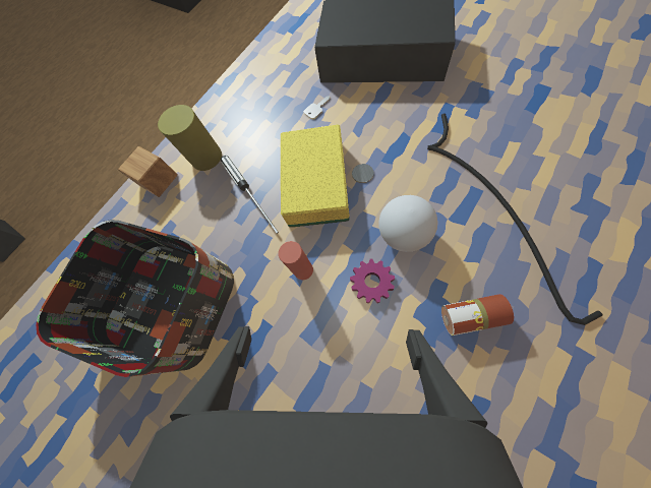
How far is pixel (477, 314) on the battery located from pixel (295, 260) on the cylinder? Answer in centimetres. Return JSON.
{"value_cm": 15.7}
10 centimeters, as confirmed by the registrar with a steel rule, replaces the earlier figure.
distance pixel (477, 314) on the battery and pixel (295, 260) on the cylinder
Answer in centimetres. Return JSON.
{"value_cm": 10}
